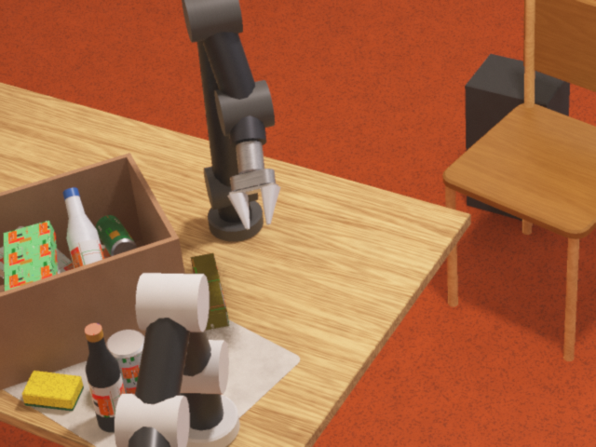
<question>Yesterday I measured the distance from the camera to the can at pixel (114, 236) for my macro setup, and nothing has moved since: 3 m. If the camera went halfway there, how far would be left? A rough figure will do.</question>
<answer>1.5 m</answer>
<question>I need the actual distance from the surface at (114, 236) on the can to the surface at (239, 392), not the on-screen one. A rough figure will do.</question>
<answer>~0.4 m</answer>
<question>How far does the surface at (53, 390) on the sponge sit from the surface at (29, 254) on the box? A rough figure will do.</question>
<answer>~0.3 m</answer>
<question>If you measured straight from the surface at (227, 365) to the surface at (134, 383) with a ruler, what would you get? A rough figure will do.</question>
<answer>~0.2 m</answer>
